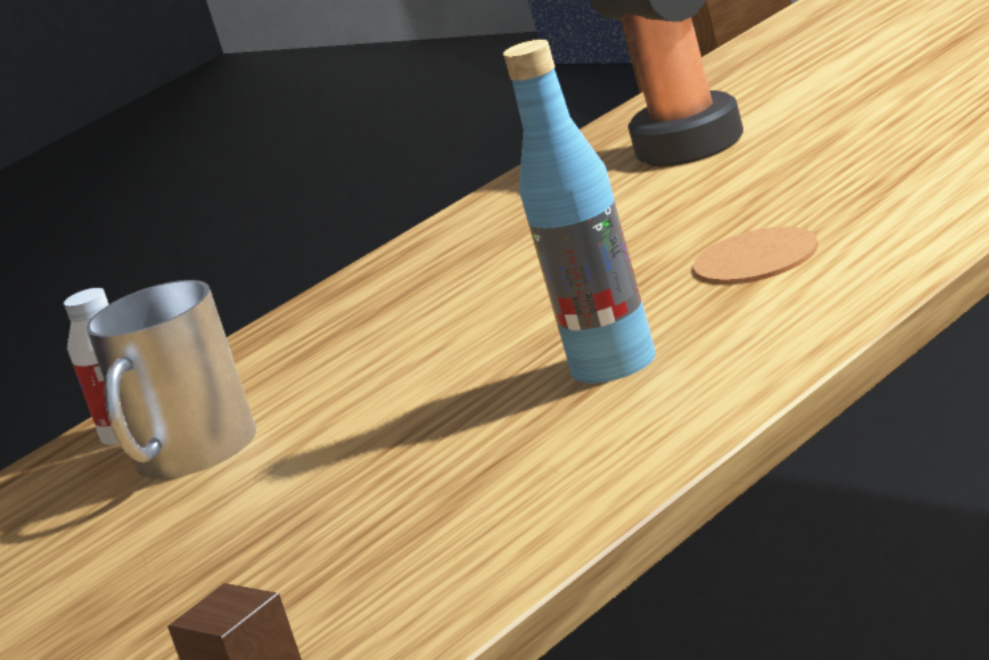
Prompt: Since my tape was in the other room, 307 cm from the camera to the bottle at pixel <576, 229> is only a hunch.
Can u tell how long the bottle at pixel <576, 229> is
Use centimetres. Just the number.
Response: 24

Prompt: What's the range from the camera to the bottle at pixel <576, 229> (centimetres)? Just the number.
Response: 141

